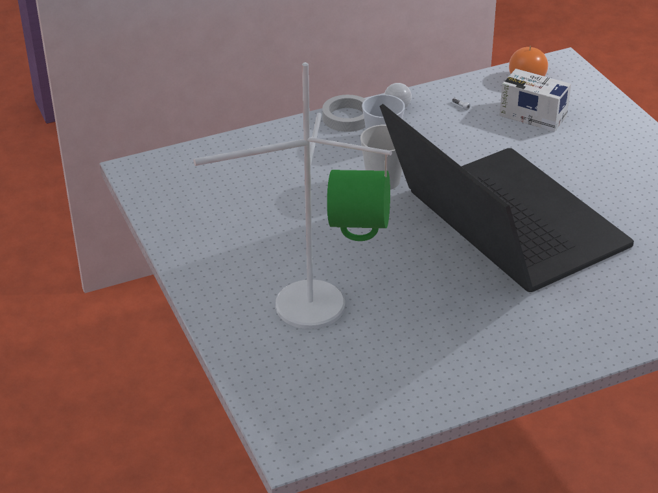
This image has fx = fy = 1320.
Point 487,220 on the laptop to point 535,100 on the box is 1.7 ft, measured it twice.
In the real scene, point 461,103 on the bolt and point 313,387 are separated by 2.9 ft, point to point.
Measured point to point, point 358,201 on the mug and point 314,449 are 1.3 ft apart.
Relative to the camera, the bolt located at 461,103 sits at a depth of 9.1 ft.
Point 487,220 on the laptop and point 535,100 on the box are 1.7 ft apart.
